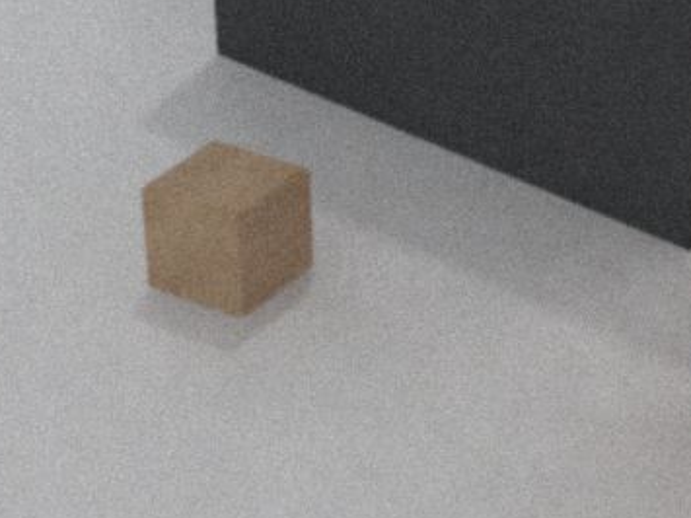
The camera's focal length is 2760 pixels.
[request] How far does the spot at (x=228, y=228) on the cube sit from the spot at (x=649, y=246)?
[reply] As the crow flies, the spot at (x=228, y=228) on the cube to the spot at (x=649, y=246) is 5 in.
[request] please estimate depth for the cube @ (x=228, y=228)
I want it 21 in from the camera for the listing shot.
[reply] Measured from the camera, the cube @ (x=228, y=228) is 30 in away.
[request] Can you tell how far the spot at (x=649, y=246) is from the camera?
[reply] The camera is separated from the spot at (x=649, y=246) by 31.7 in.
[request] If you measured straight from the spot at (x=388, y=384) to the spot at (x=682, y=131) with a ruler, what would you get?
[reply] Between the spot at (x=388, y=384) and the spot at (x=682, y=131), the distance is 4.6 in.
